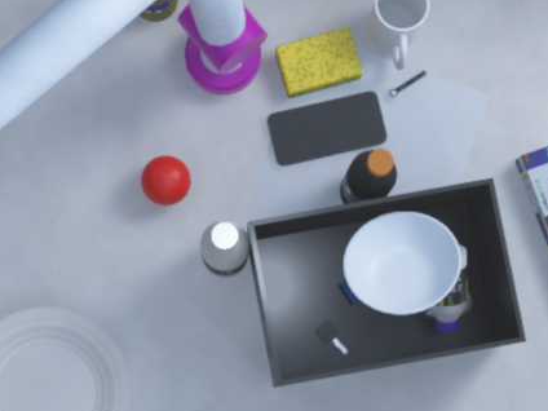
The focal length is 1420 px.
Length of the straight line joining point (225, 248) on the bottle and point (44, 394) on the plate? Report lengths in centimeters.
37 cm
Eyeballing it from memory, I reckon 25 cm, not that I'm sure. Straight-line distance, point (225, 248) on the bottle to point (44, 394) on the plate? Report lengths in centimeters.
37 cm
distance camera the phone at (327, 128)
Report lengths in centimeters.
188 cm
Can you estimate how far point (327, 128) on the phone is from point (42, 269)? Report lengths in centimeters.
42 cm
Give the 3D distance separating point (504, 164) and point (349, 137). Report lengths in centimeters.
21 cm
